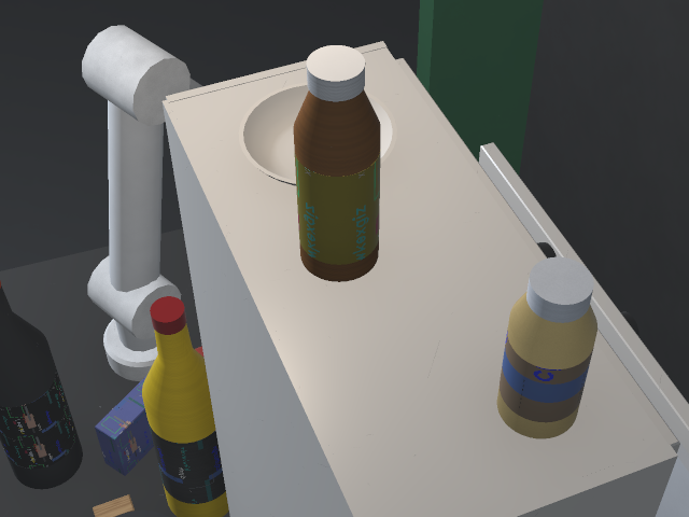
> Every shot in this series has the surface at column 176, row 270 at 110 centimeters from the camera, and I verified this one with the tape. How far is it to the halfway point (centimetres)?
55 centimeters
